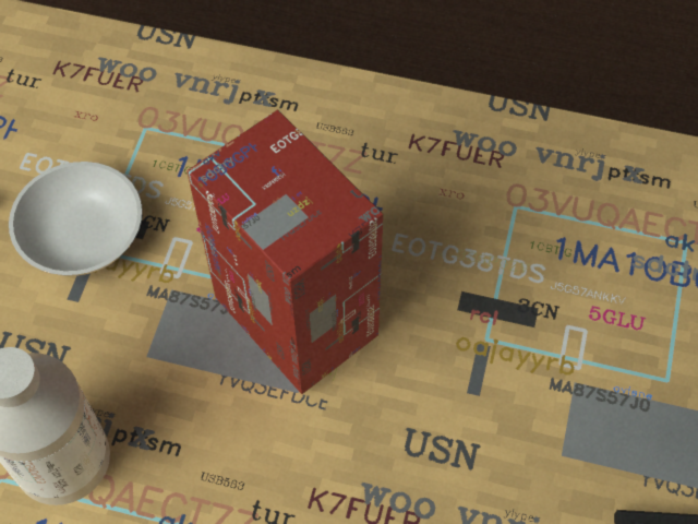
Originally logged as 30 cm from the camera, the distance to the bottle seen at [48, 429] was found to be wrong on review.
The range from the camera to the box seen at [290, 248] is 64.3 cm.
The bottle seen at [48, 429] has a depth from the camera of 65.3 cm.
